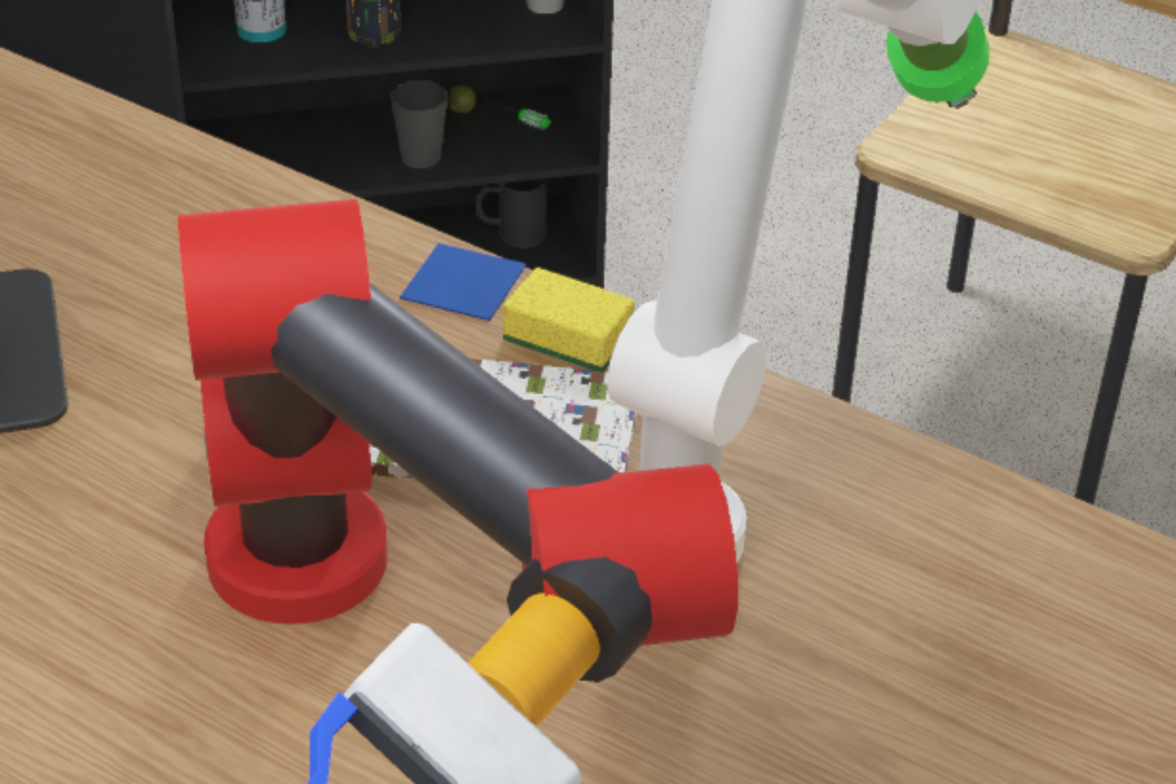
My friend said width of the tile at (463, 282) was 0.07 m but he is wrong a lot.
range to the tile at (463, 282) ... 2.02 m
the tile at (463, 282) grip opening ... 0.09 m
